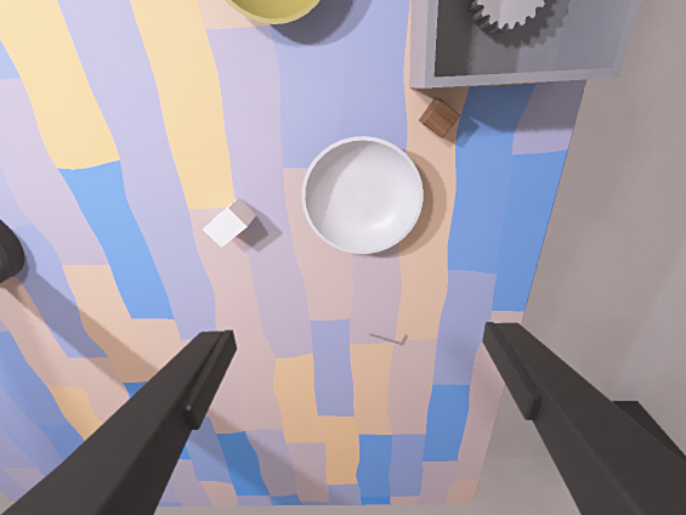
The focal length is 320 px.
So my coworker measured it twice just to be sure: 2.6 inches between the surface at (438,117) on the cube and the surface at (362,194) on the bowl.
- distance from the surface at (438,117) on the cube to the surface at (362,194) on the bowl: 2.6 inches
